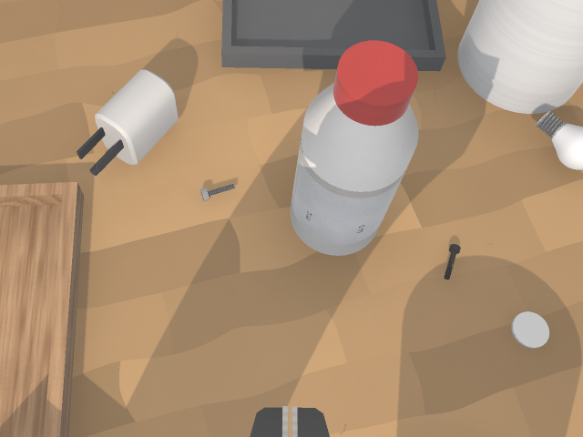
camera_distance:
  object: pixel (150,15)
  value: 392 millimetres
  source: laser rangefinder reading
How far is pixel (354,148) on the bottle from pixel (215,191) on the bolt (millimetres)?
112 millimetres

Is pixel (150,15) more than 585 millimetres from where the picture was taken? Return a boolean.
false

